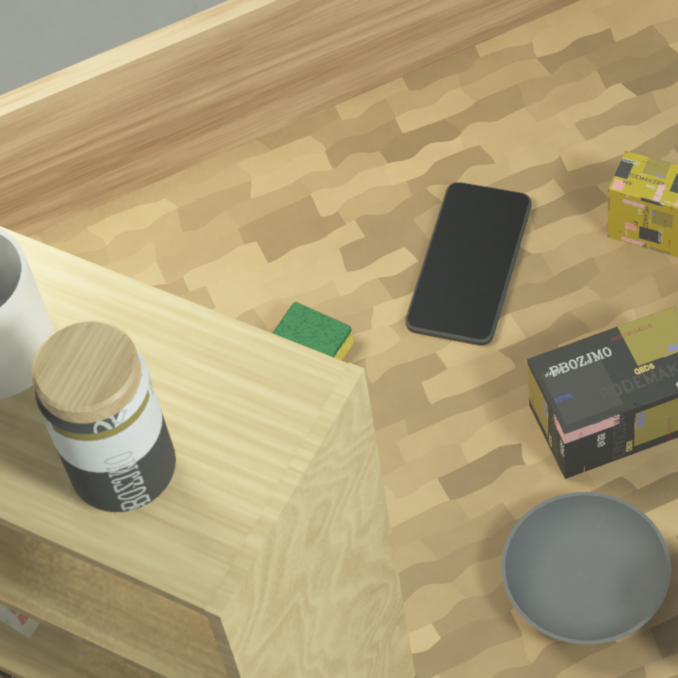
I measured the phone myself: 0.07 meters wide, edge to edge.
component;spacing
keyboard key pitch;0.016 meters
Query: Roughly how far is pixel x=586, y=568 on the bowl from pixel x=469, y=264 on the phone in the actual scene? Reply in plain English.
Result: Going straight from pixel x=586, y=568 on the bowl to pixel x=469, y=264 on the phone covers 0.28 meters.
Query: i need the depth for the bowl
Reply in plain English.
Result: The camera sees the bowl at a depth of 1.49 meters.
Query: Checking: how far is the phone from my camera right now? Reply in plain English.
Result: The camera is separated from the phone by 1.63 meters.
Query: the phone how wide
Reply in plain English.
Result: For the phone, the width is 0.07 meters.
